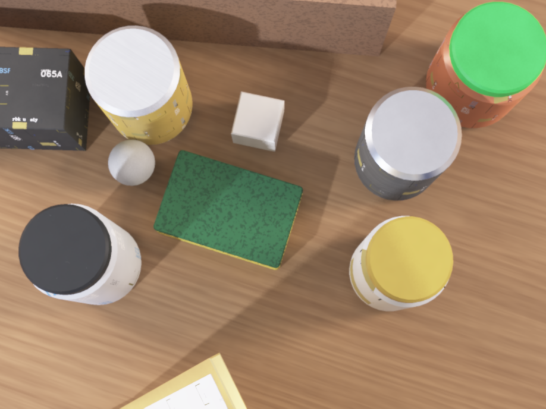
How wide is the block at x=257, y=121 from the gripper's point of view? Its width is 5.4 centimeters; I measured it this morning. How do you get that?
Real size = 5.4 cm (as stated)
No estimate is needed, so the answer is 5.4 cm.
